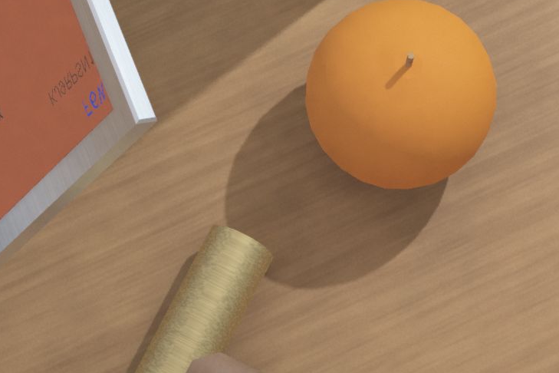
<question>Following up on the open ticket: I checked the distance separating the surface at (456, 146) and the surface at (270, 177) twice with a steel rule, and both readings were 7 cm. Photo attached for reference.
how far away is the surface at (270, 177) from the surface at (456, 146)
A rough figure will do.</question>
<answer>7 cm</answer>
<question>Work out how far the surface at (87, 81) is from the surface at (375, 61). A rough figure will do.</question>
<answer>roughly 13 cm</answer>
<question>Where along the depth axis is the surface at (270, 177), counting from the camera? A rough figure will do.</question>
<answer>roughly 64 cm</answer>
